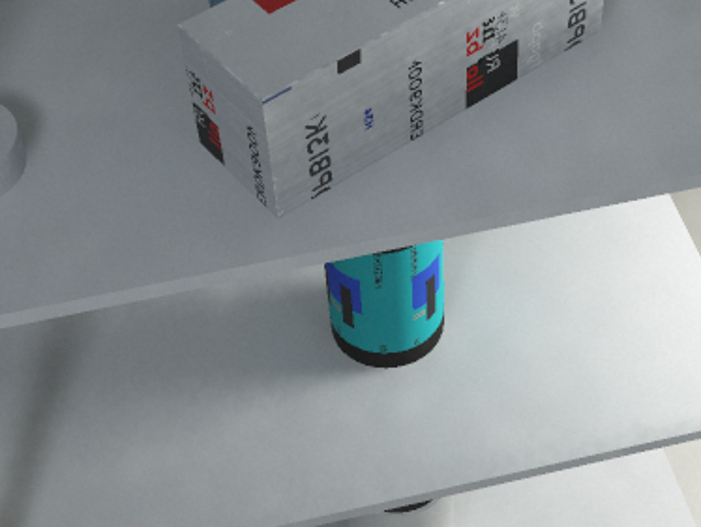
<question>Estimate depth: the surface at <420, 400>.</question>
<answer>84.3 centimeters.</answer>
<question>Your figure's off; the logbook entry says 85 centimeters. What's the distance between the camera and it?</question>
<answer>85 centimeters.</answer>
